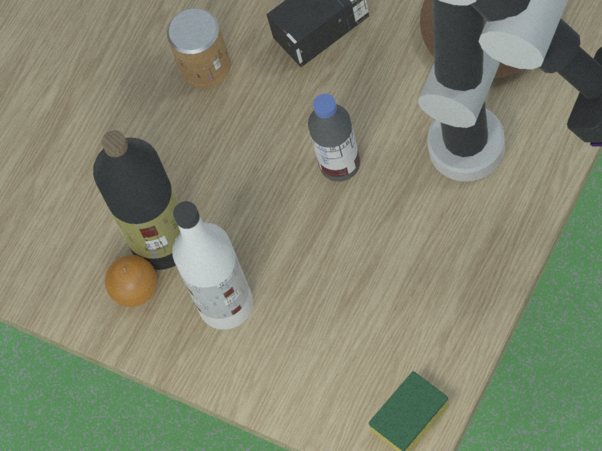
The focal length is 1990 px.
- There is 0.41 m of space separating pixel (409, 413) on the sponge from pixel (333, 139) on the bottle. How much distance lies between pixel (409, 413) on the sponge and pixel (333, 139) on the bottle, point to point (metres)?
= 0.41
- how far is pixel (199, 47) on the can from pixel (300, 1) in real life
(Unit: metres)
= 0.18
